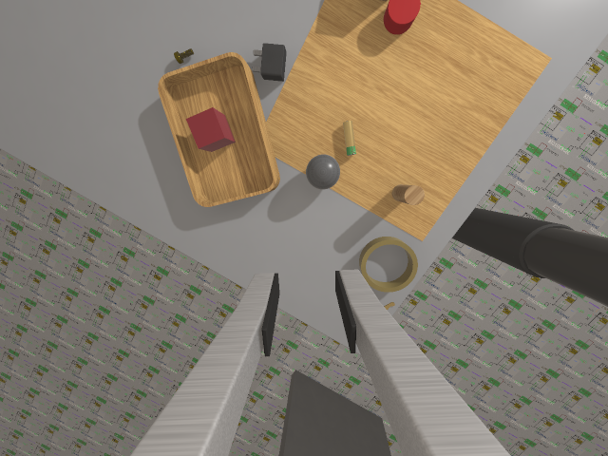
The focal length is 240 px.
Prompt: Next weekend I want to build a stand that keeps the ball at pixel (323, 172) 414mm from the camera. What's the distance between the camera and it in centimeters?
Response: 34.6

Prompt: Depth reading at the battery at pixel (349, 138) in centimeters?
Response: 37.1

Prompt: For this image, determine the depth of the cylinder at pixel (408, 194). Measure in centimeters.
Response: 33.5

